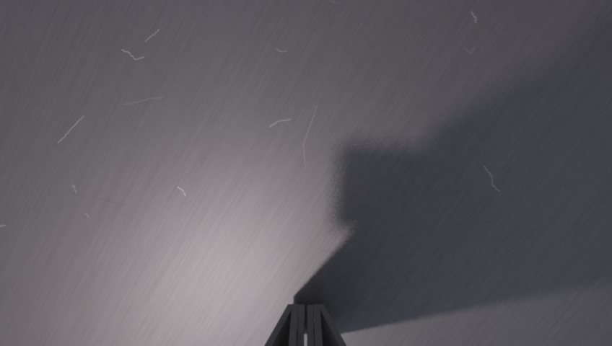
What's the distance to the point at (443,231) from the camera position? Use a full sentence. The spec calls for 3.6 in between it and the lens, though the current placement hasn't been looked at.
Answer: The distance between the lens and the point at (443,231) is 4.3 in.
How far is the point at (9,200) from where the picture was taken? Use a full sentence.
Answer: Relative to the camera, the point at (9,200) sits at a depth of 5.2 in.
